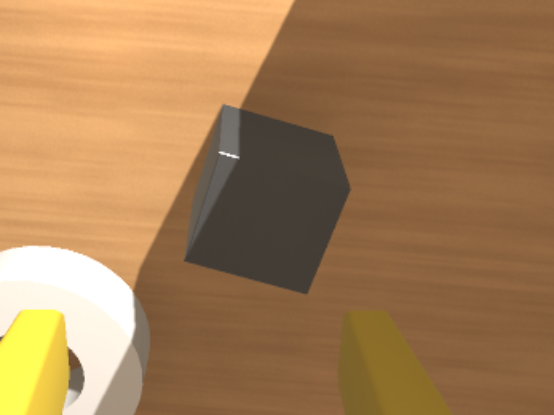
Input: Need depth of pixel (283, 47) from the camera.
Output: 7.2 inches or so.
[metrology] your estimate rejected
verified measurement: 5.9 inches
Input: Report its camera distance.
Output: The depth is 5.9 inches.
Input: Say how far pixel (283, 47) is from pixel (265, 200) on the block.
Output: It comes to 1.5 inches.
